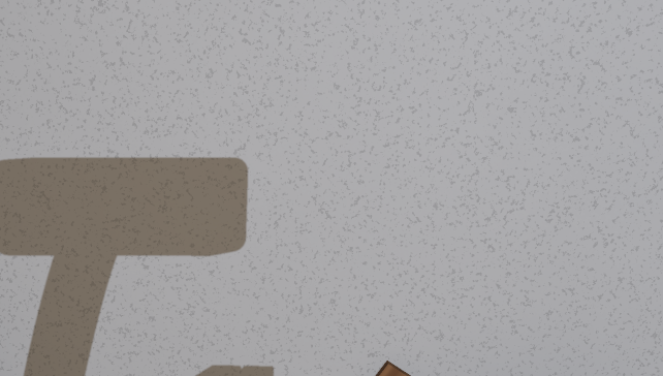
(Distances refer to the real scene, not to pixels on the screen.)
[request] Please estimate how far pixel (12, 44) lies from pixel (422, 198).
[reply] Approx. 12.8 centimetres.
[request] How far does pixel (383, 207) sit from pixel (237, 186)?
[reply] Approx. 4.5 centimetres.
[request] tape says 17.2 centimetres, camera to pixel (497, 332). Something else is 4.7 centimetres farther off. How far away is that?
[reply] 21.9 centimetres.
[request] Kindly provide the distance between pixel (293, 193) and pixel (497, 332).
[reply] Approx. 7.7 centimetres.
